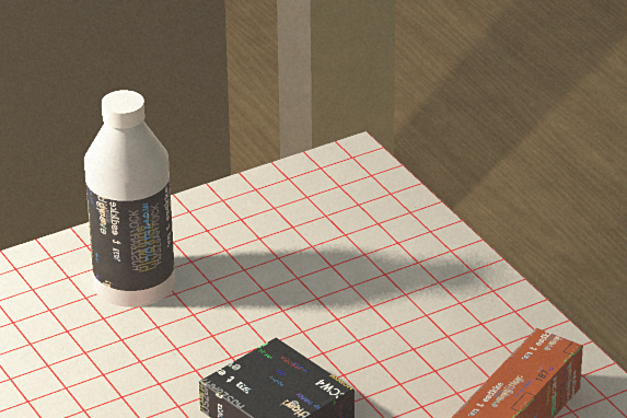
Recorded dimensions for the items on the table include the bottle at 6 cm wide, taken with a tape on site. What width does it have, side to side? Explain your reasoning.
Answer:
Physical span: about 6.0 cm (your figure)
There's nothing to calculate: the width is 6.0 cm.
